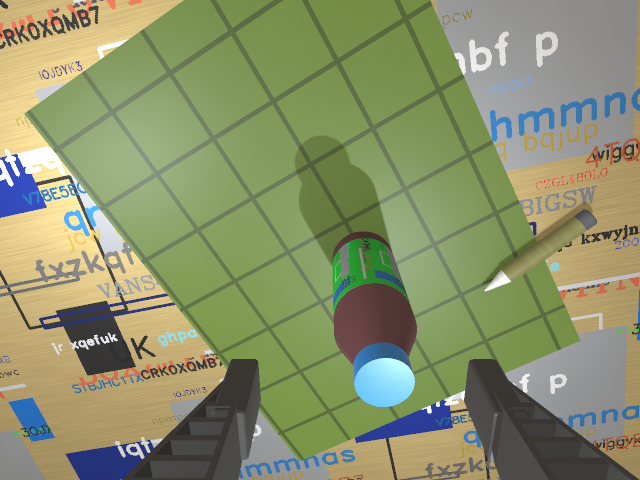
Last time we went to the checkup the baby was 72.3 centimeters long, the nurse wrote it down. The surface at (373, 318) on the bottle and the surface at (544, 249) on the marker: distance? 17.8 centimeters.
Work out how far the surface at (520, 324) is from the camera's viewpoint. 38.4 centimeters.
